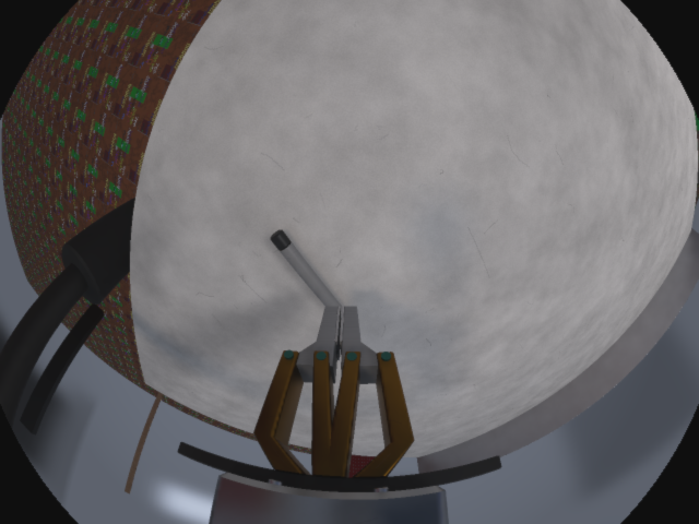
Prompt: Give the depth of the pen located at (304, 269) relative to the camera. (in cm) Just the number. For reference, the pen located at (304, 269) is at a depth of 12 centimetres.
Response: 12

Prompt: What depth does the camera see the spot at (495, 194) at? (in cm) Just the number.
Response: 10.4

